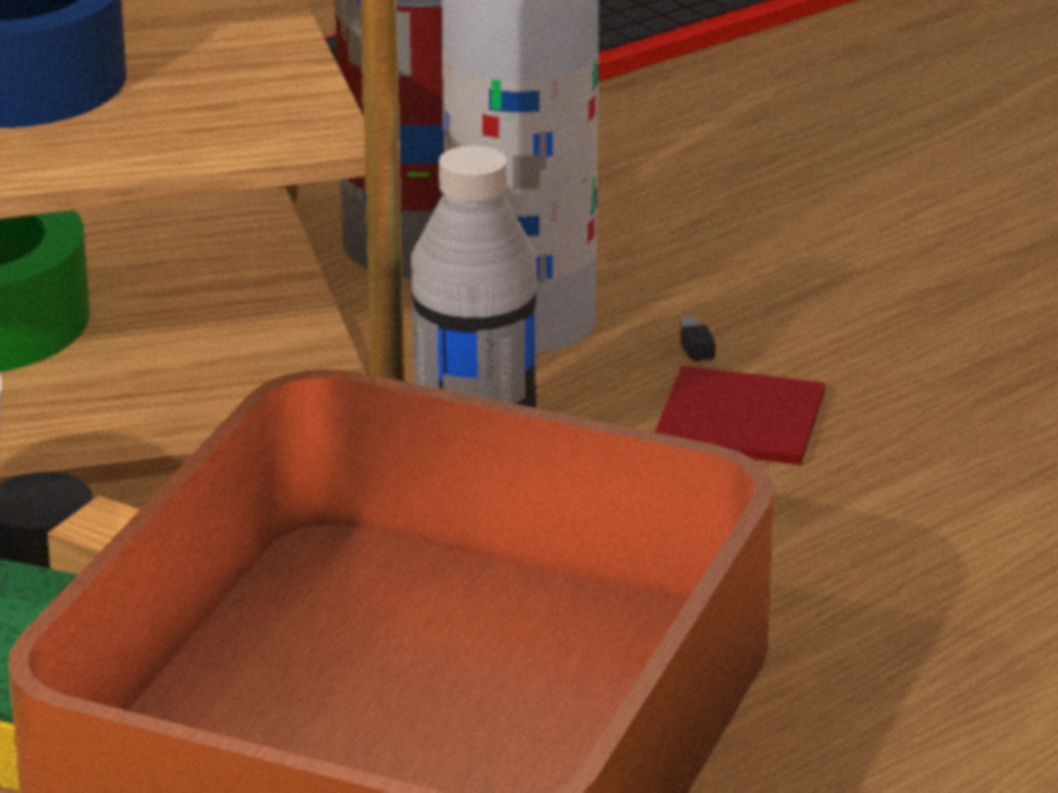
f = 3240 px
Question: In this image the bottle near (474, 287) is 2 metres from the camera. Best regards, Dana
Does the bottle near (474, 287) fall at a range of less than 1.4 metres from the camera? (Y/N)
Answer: N

